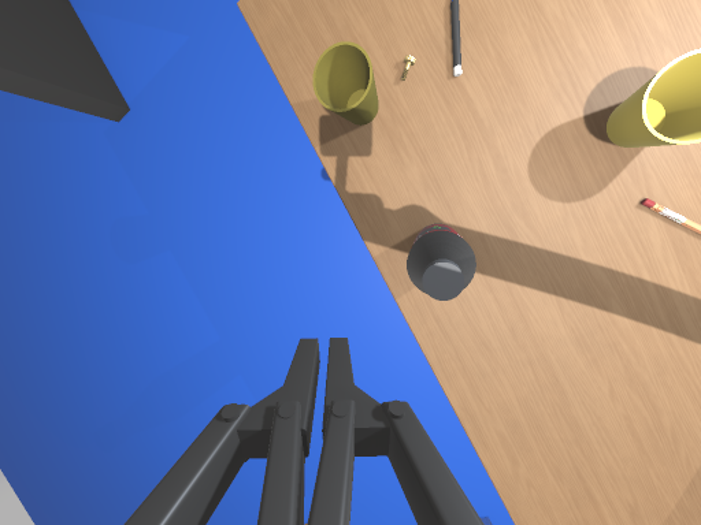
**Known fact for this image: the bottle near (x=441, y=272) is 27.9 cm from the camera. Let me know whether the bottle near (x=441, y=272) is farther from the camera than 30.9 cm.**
no

